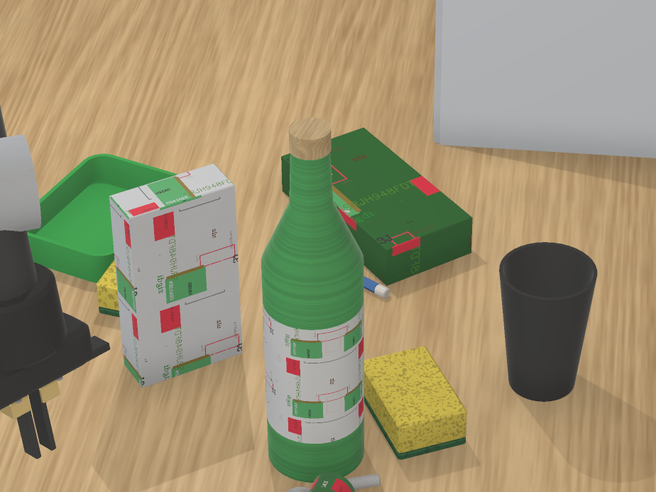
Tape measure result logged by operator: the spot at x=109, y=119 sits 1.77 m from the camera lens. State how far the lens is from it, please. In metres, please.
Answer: 1.77
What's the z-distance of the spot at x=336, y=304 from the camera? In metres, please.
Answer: 1.33
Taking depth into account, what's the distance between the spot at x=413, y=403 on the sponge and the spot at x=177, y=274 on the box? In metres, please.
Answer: 0.18
